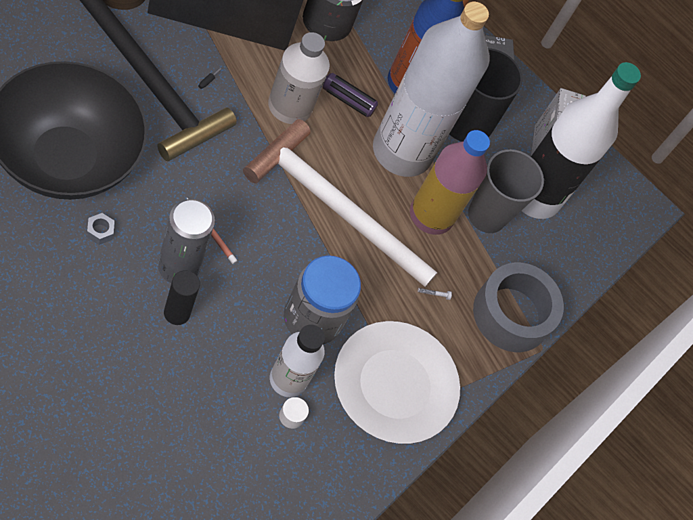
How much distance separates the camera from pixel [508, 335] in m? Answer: 1.61 m
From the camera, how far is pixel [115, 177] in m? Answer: 1.59 m
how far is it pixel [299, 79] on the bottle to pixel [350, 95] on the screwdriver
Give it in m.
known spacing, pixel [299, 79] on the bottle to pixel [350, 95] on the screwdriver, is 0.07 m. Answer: 0.07 m
